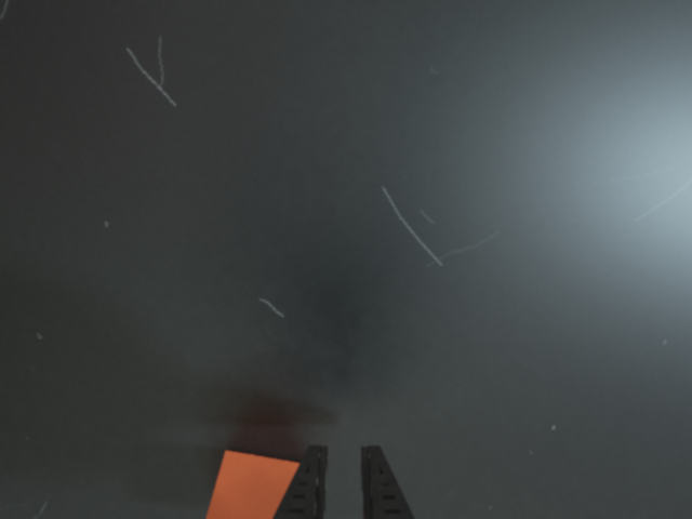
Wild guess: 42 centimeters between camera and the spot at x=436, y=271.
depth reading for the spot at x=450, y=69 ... 10.4 centimeters
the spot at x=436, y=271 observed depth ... 12.7 centimeters
